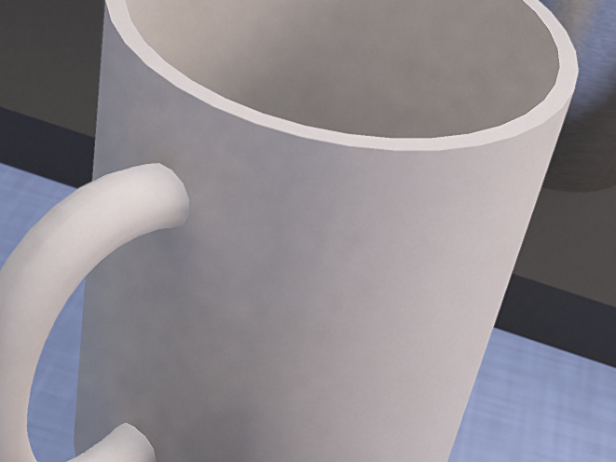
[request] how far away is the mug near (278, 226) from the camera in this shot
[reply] approx. 0.186 m
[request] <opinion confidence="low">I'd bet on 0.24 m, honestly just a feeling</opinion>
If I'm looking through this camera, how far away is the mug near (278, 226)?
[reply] approx. 0.186 m
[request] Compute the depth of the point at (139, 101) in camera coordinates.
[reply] approx. 0.19 m
